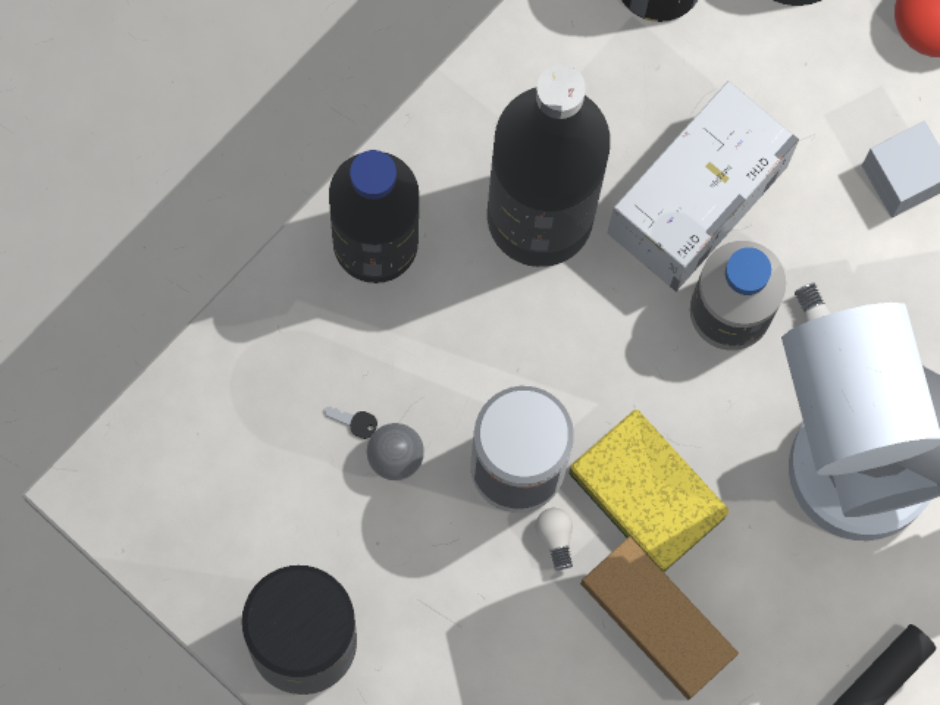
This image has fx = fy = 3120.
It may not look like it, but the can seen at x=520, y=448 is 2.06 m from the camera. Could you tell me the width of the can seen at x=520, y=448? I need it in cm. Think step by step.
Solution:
Distance = 206.0 cm, as given
Edge pixels: (473, 437), (567, 460)
Apparent span = √((567 − 473)² + (460 − 437)²) = 97 px
Physical span = distance × apparent span / focal length = 206.0 × 97 / 3120 = 6.4 cm
